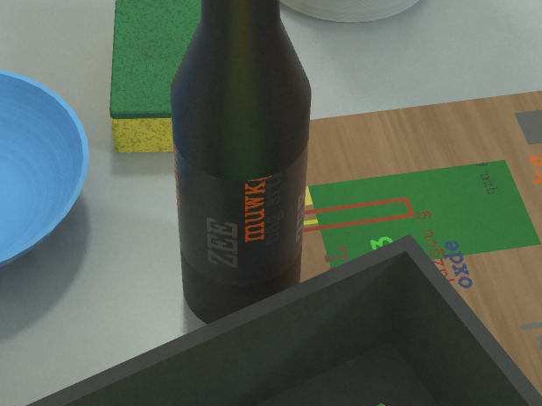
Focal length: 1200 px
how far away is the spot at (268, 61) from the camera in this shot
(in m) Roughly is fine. 0.47
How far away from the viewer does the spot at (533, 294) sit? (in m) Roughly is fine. 0.61
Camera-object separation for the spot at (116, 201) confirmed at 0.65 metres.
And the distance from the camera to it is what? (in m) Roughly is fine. 0.65
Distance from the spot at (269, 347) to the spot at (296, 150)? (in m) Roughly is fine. 0.09
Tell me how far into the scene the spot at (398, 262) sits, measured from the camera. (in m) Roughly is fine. 0.54
